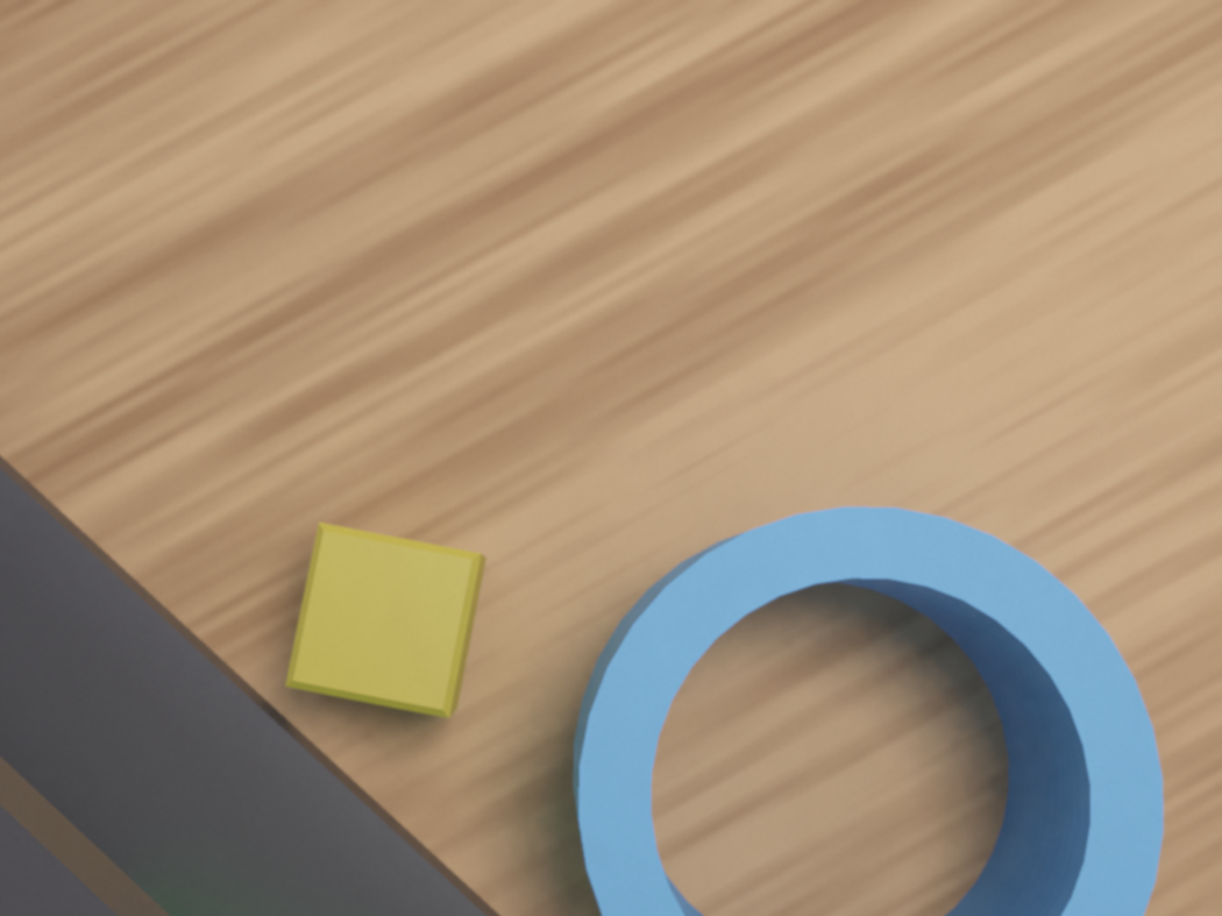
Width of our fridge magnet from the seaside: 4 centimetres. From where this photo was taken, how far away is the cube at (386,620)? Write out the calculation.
Real size ≈ 3.2 cm
Edge pixels: (302, 604), (470, 636)
Size in pixels = √((470 - 302)² + (636 - 604)²) = 171 px
Focal length ≈ 1570 px
Depth = focal length · real size / size in pixels = 1570 · 3.2 / 171 = 29.4 cm
